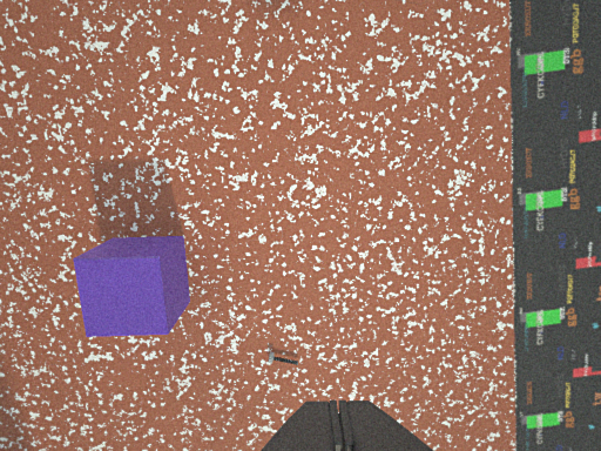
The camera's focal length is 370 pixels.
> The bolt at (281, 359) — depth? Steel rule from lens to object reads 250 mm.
250 mm
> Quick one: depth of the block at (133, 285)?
195 mm
